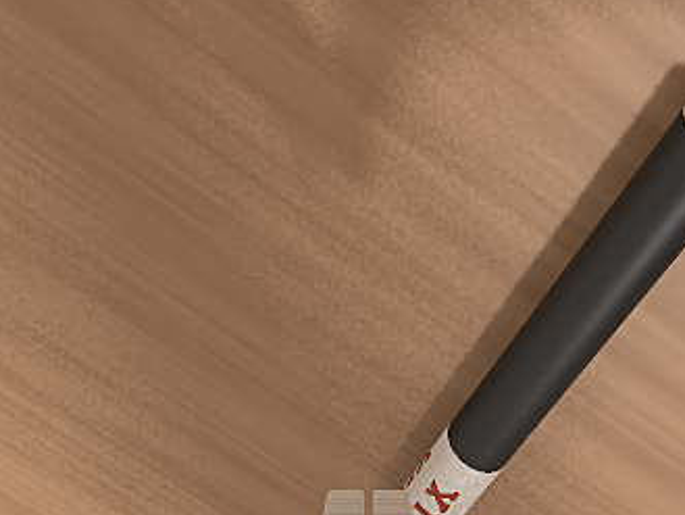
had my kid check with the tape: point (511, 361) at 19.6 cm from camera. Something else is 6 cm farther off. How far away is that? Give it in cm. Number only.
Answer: 25.6
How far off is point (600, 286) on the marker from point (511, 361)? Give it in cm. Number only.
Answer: 2.8
